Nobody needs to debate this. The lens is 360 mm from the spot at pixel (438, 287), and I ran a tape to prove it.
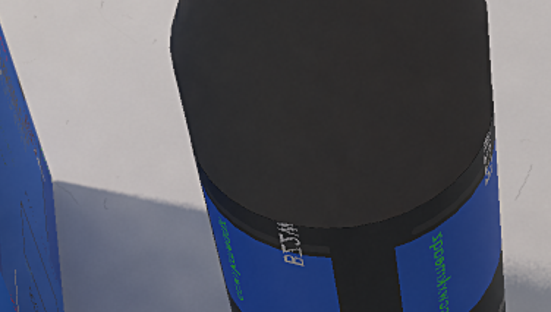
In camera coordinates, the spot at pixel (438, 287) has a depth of 360 mm.
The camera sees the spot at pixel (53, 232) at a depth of 470 mm.
